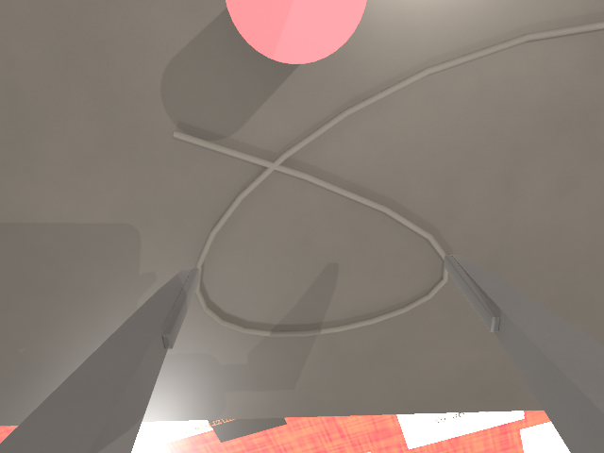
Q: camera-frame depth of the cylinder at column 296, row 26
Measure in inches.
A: 4.2 inches
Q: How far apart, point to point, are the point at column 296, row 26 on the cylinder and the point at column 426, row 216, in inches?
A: 5.5 inches
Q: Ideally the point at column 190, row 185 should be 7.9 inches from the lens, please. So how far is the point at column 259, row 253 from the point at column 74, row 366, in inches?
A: 5.3 inches
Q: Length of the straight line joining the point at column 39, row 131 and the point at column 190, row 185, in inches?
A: 2.8 inches
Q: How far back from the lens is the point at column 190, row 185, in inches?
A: 8.3 inches
